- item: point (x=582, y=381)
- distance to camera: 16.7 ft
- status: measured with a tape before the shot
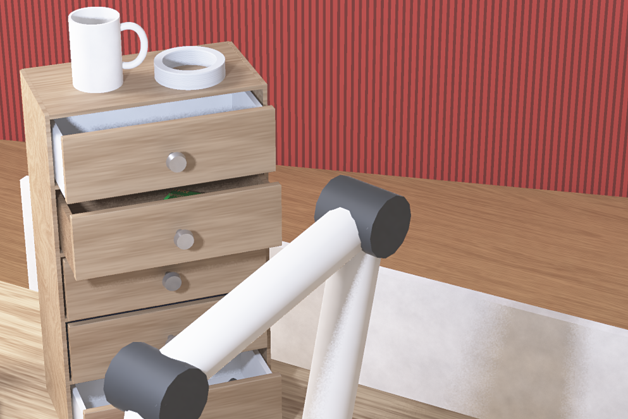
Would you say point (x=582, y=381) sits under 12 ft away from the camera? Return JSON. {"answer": false}
